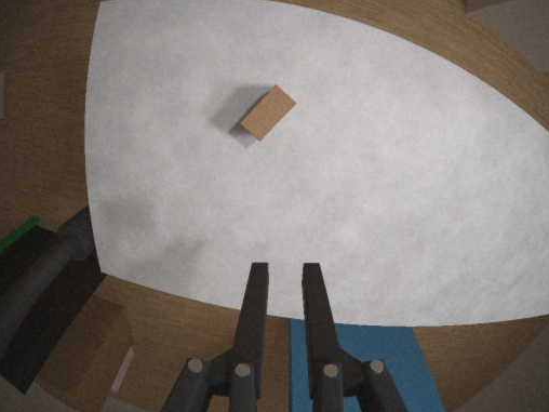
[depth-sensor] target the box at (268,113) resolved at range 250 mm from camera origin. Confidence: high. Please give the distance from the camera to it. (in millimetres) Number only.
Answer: 250
